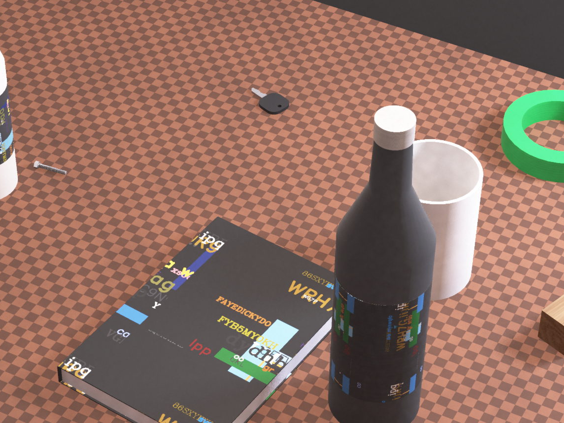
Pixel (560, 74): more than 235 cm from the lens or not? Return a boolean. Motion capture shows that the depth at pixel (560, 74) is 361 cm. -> true
